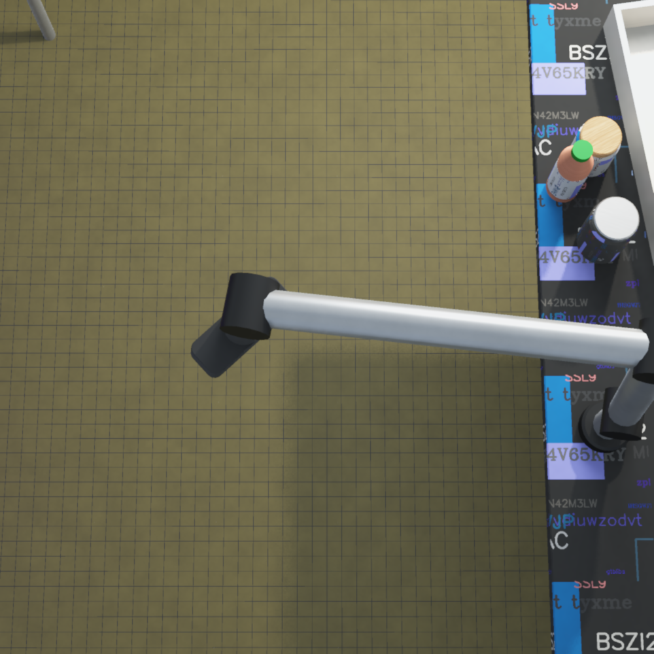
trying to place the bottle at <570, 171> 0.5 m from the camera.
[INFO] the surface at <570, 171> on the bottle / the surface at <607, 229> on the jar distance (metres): 0.1
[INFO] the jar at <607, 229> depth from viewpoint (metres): 1.88
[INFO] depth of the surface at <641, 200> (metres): 2.01
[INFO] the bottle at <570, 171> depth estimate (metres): 1.9
